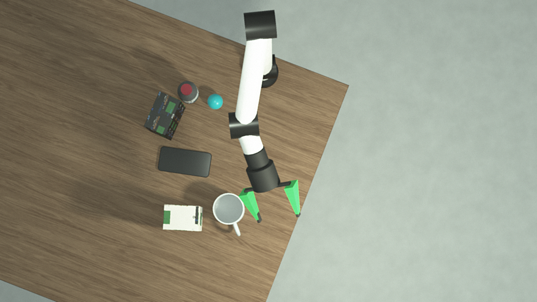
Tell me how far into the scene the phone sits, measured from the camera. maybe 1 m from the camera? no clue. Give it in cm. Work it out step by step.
Real size ≈ 14.3 cm
Endpoints: (159, 158), (210, 165)
Size in the image = √((210 − 159)² + (165 − 158)²) = 51 px
Focal length ≈ 1150 px
Distance from the camera = focal length × real size / size in the image = 1150 × 14.3 / 51 = 322.5 cm
